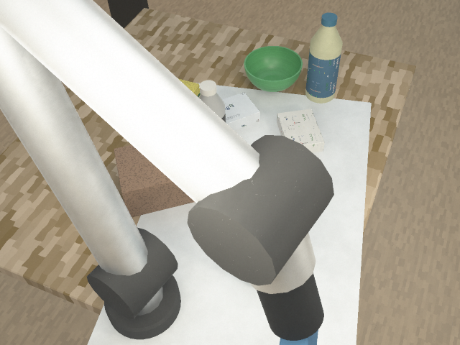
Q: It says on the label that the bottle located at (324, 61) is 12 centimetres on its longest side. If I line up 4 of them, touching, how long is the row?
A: 48 centimetres
